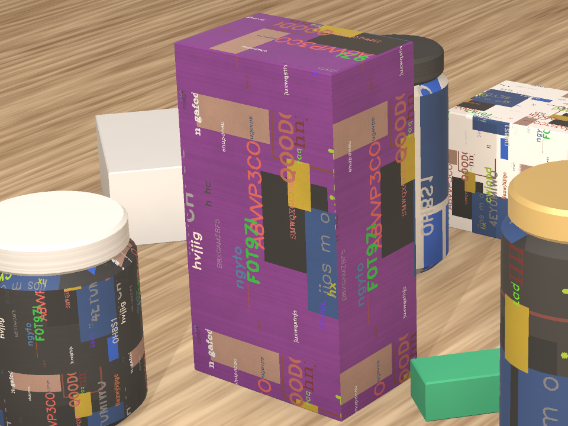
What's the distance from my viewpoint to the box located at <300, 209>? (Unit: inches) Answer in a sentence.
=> The camera is separated from the box located at <300, 209> by 32.7 inches.
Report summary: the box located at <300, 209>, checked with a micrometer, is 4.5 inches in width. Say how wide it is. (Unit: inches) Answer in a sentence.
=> Edge to edge, the box located at <300, 209> spans 4.5 inches.
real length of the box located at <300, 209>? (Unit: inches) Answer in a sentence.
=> Along its longest axis, the box located at <300, 209> measures 7.5 inches.
